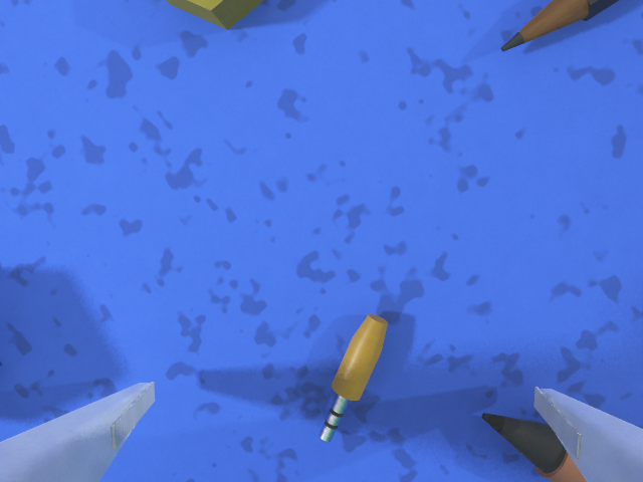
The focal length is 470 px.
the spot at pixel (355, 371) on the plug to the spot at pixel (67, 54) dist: 103 mm.
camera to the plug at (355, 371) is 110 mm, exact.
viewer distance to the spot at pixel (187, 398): 122 mm.
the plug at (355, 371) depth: 110 mm.
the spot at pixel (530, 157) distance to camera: 108 mm.
